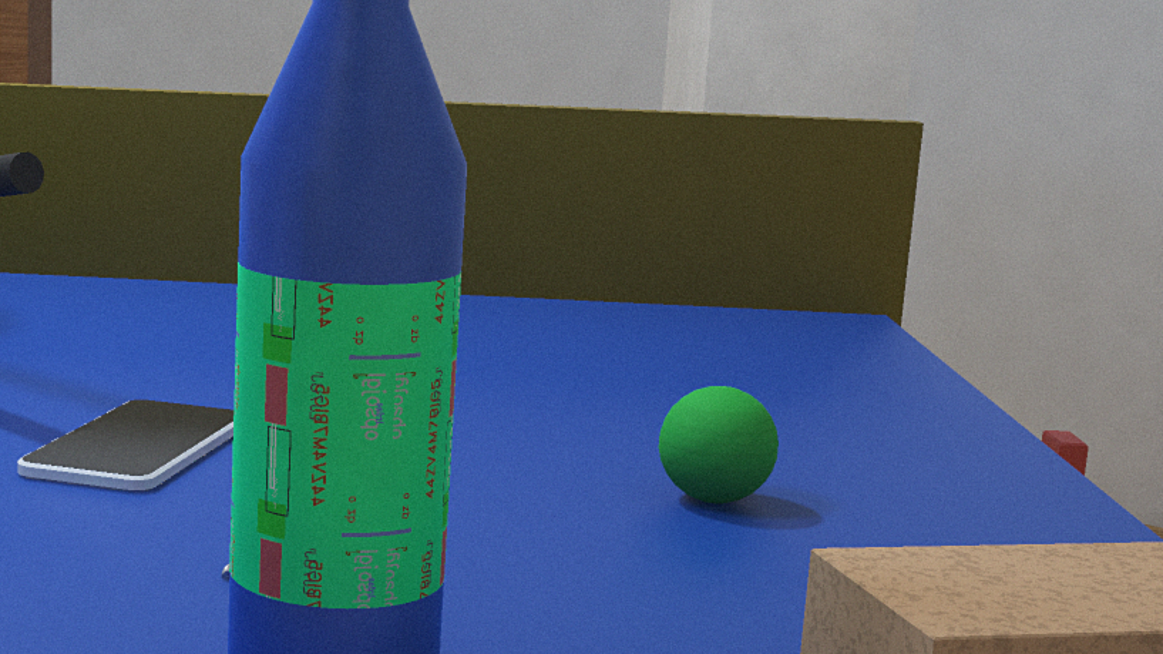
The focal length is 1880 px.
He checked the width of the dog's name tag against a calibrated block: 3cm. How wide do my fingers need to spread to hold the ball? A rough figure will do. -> 5cm
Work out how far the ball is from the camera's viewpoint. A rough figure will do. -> 88cm
